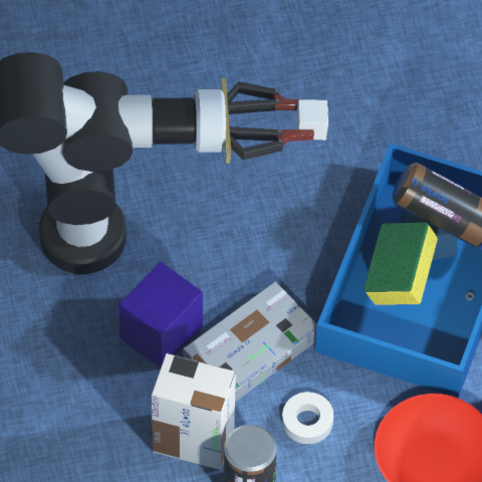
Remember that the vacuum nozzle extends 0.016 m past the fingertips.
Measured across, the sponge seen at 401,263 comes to 0.08 m.
